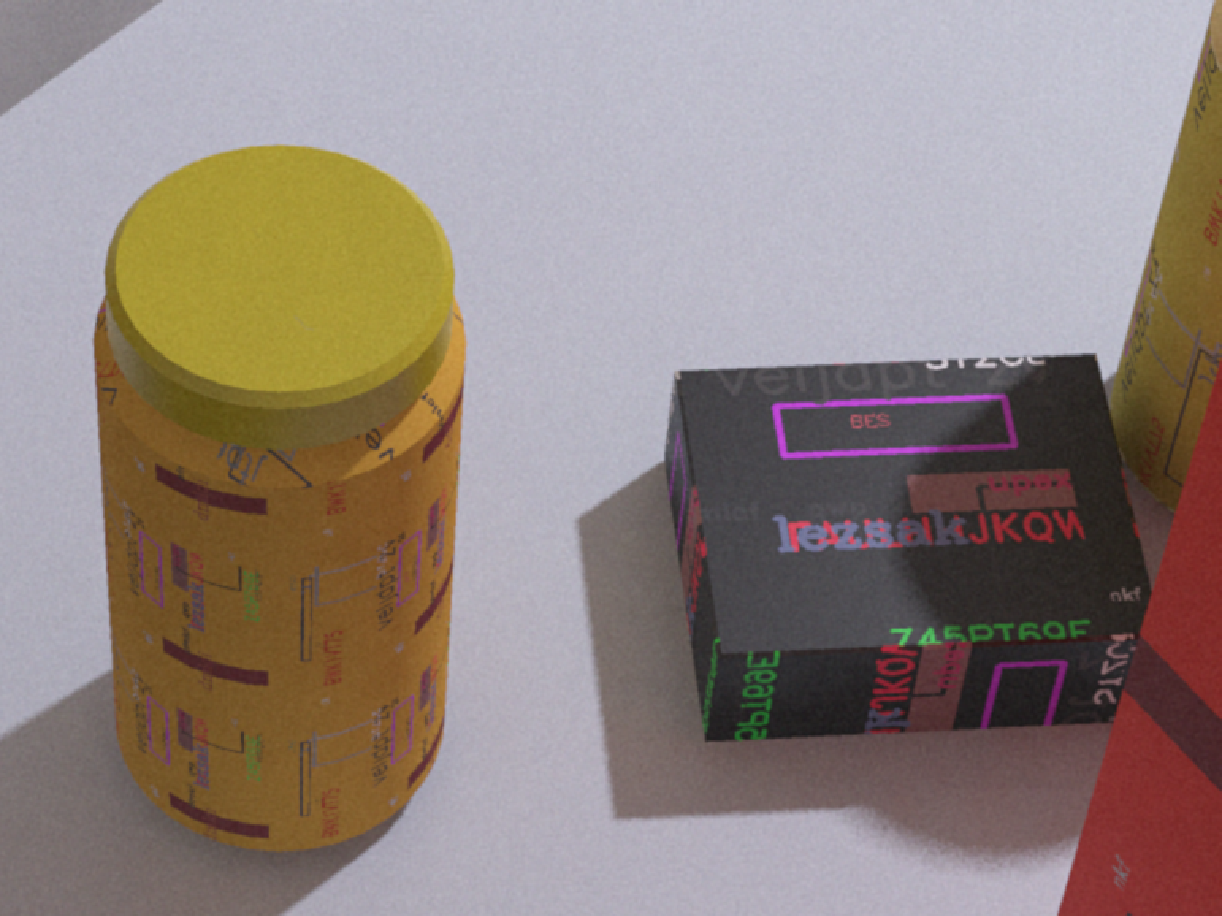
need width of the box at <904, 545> Approximately 9.2 centimeters.
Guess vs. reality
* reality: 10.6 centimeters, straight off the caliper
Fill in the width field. 10.6 centimeters.
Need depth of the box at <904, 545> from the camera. Approximately 90.3 centimeters.
